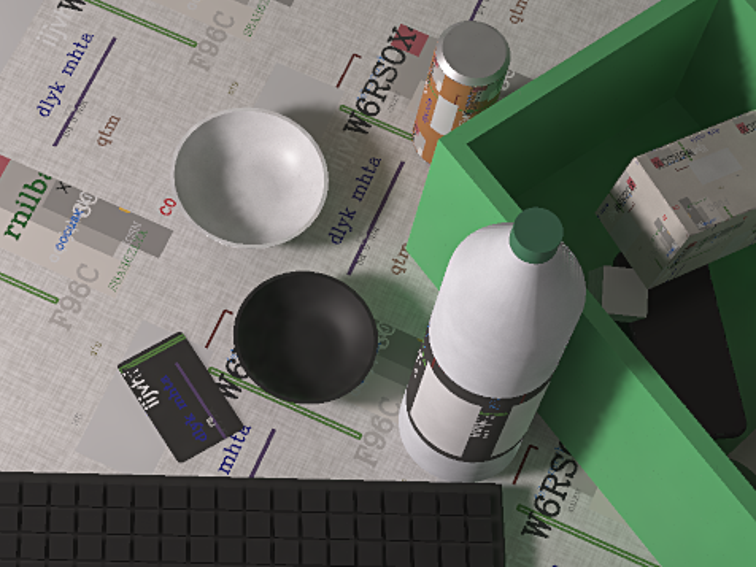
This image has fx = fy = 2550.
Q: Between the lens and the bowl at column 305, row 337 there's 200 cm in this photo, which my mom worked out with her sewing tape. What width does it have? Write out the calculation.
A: Depth = 200.0 cm (from the question)
Edges: (234, 338), (377, 338)
Span in pixels = 377 - 234 = 143 px
Physical span = depth · span in pixels / focal length = 200.0 · 143 / 2550 = 11.2 cm
